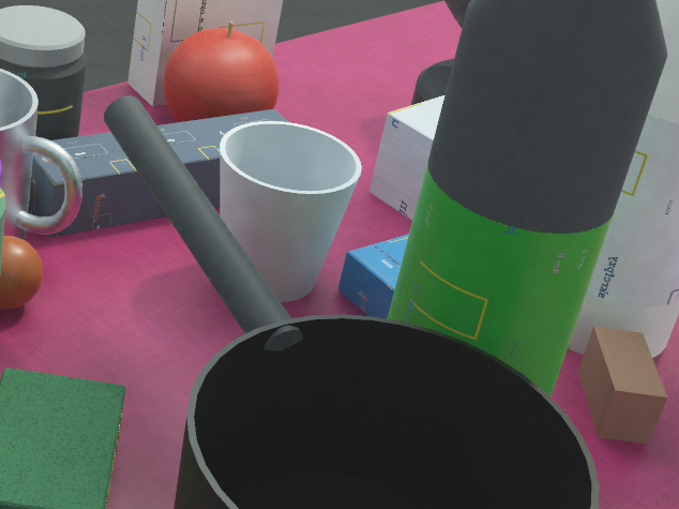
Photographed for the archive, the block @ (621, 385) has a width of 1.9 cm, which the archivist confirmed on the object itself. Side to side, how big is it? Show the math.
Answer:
Actual span = 1.9 cm (given)
Answer: 1.9 cm
